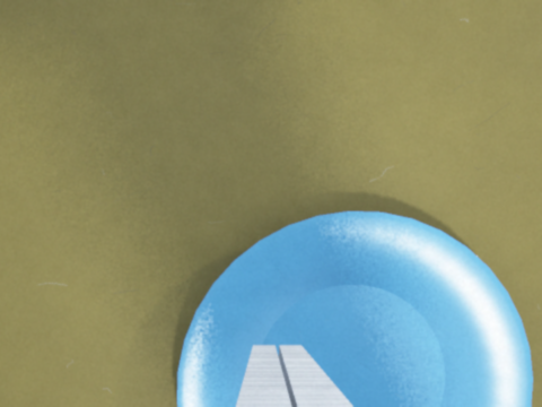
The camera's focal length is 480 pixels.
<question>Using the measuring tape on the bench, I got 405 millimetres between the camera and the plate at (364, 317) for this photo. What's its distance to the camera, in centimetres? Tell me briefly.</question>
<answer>40.5 cm.</answer>
